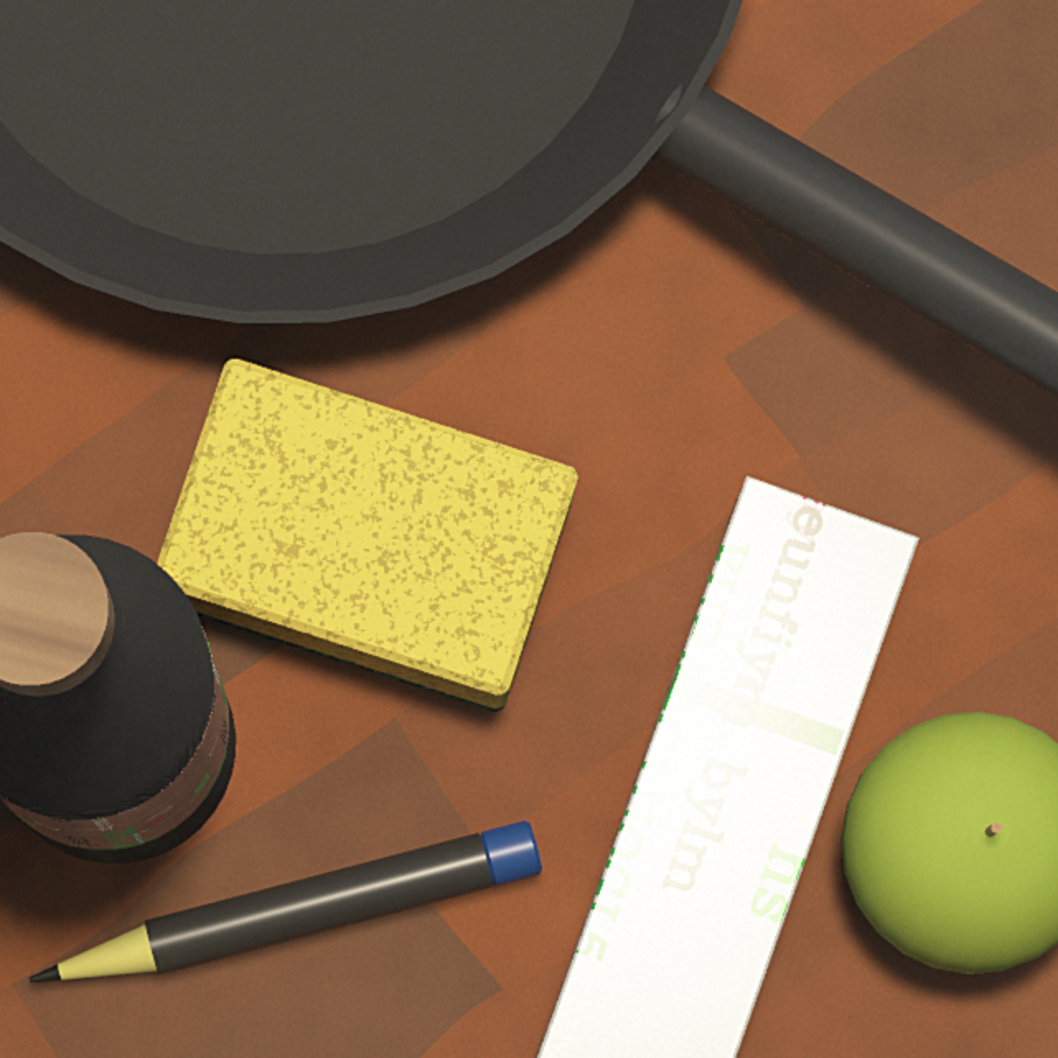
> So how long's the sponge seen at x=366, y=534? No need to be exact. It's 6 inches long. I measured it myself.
It's 6 inches long.
